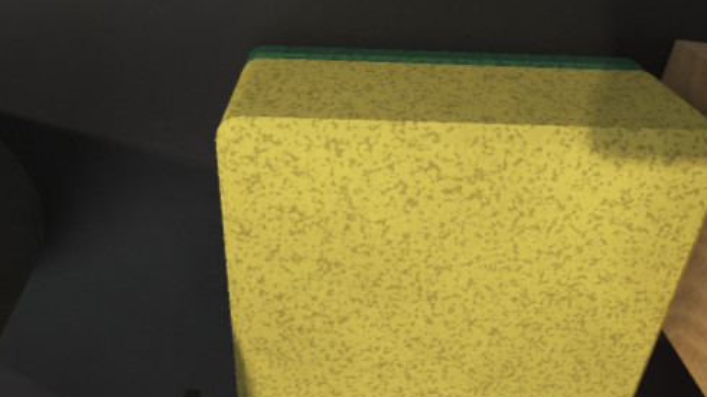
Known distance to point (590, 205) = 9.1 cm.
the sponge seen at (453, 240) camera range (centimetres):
9.4
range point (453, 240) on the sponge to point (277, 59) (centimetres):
4.5
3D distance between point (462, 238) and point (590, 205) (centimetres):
2
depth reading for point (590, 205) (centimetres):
9.1
